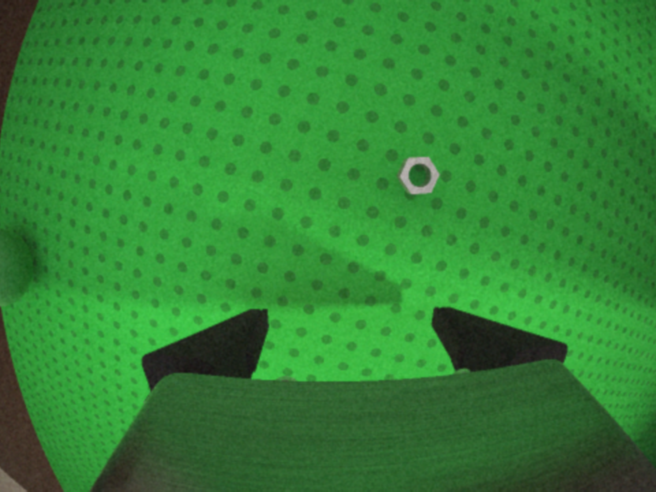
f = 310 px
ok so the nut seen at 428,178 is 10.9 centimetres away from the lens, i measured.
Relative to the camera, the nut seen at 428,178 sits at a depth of 10.9 centimetres.
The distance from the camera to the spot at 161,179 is 11.4 centimetres.
